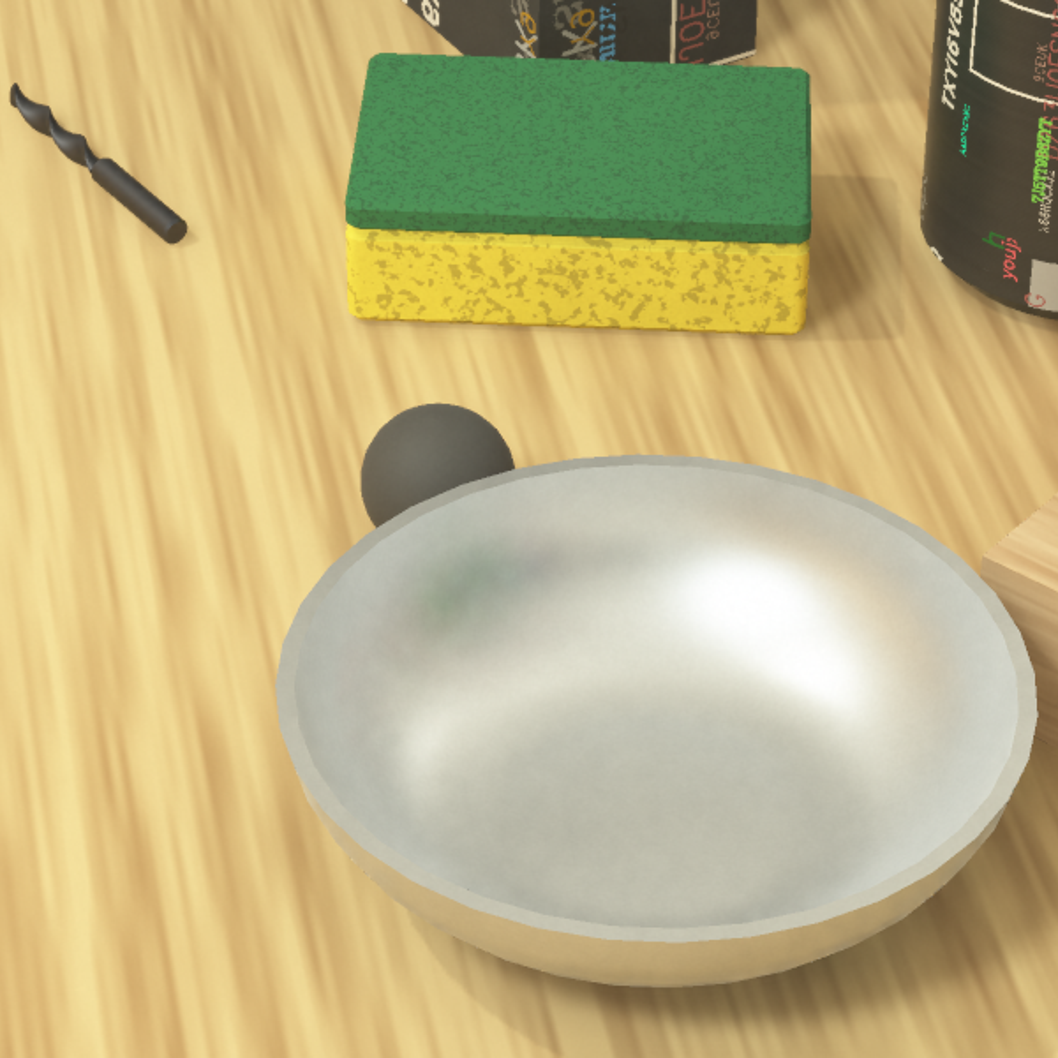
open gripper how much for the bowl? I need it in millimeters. 120 millimeters
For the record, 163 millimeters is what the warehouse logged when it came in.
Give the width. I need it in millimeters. 163 millimeters
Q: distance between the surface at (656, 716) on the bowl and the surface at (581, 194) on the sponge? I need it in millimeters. 176 millimeters
